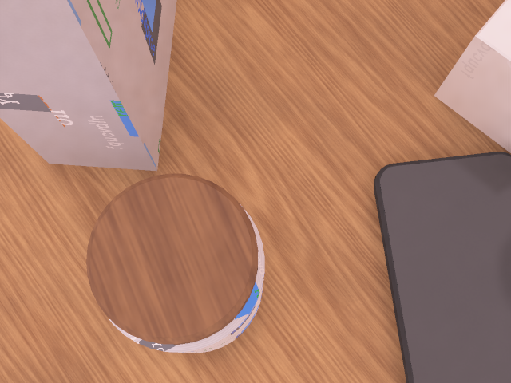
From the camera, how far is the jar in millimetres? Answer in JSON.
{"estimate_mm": 209}
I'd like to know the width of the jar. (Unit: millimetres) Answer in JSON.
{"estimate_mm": 61}
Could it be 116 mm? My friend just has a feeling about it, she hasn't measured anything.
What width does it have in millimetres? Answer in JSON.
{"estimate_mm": 61}
